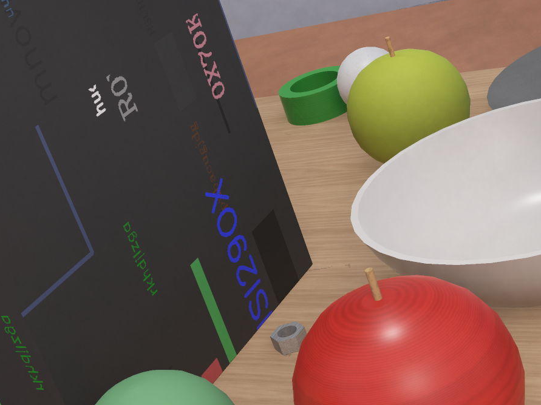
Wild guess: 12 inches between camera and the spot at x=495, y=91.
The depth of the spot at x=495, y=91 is 24 inches.
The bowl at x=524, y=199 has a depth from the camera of 19 inches.
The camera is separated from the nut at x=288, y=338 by 18 inches.
